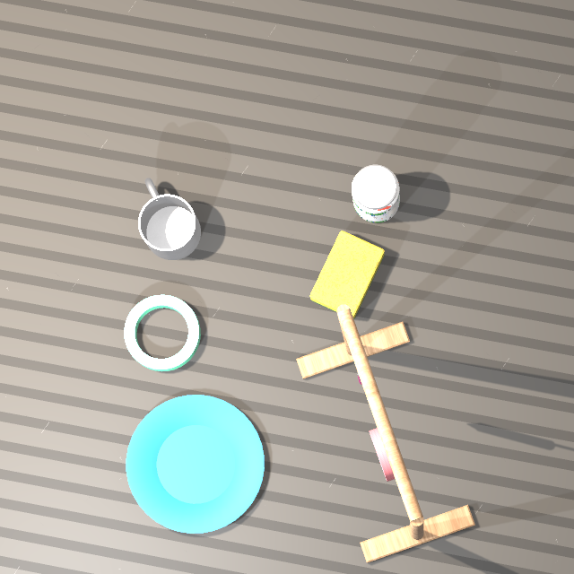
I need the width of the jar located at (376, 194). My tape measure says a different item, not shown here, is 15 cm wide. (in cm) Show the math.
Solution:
Distance ≈ 331.4 cm
Endpoints: (352, 194), (399, 194)
Size in the image = 399 − 352 = 47 px
Focal length ≈ 2400 px
Actual size = distance × size in the image ÷ focal length = 331.4 × 47 ÷ 2400 = 6.5 cm
